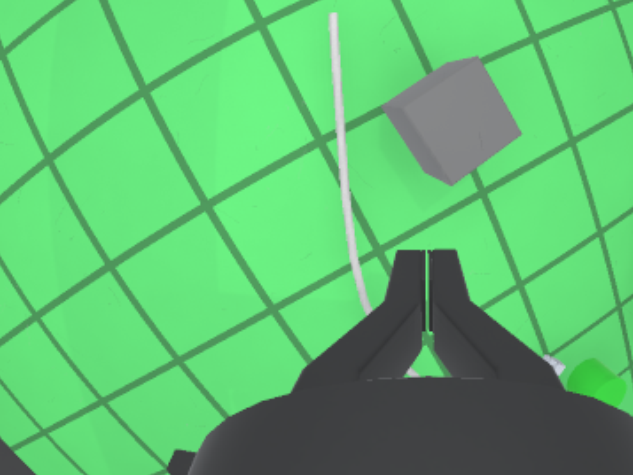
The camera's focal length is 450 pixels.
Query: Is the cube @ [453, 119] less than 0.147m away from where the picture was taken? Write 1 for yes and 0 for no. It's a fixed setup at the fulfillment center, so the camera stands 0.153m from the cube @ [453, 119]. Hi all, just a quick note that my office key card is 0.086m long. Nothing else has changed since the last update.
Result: 0
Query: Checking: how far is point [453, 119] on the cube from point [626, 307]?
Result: ~0.181m
